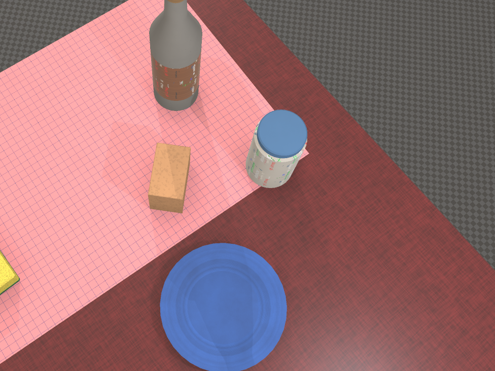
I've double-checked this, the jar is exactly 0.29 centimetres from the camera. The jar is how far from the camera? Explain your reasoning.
0.29 centimetres can't be right, so I'll go by the picture.
True span ≈ 7.3 cm
Opposite edges: (252, 137), (298, 159)
Span in the image = √((298 − 252)² + (159 − 137)²) = 51 px
Focal length ≈ 640 px
Depth = focal length × true span ÷ span in the image = 640 × 7.3 ÷ 51 = 91.6 cm
